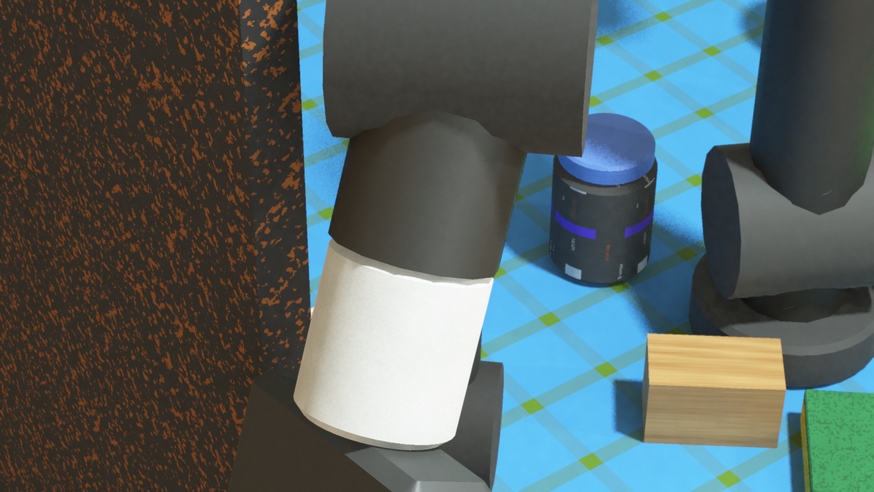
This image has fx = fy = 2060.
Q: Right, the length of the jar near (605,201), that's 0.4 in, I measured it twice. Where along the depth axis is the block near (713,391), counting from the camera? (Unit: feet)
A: approx. 4.1 ft
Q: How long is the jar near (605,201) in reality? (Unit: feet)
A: 0.4 in can't be right. It looks like about 0.4 ft.
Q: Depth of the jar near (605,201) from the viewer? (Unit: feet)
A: approx. 4.4 ft
